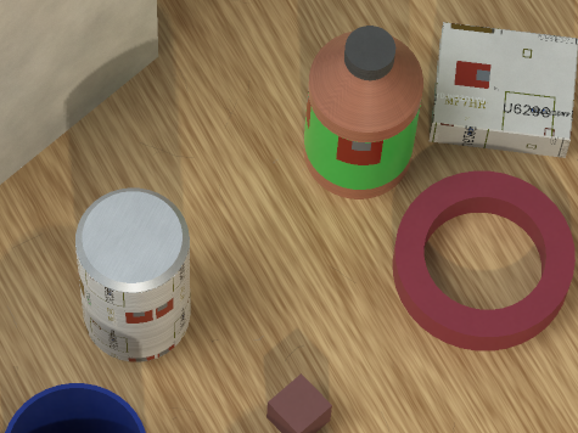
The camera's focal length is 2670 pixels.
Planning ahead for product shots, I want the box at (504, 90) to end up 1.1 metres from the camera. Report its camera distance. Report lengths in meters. Approximately 1.7 metres
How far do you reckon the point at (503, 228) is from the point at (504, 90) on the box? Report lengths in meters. Approximately 0.1 metres
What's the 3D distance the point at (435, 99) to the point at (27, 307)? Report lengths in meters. Approximately 0.3 metres
